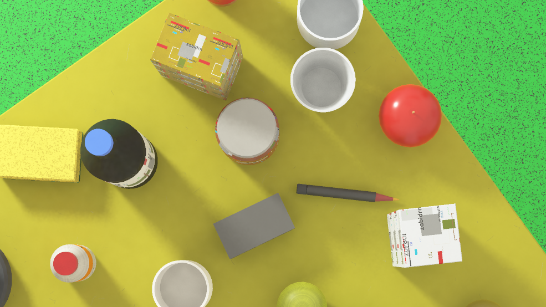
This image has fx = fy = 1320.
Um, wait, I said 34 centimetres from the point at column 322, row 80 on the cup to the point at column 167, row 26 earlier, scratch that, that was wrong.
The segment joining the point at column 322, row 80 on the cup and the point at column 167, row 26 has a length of 25 centimetres.
